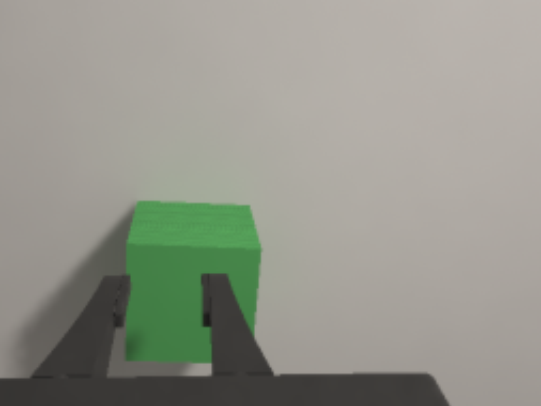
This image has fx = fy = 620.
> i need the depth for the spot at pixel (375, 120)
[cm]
About 23.4 centimetres
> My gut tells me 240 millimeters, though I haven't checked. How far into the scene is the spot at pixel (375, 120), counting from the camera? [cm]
About 23.4 centimetres
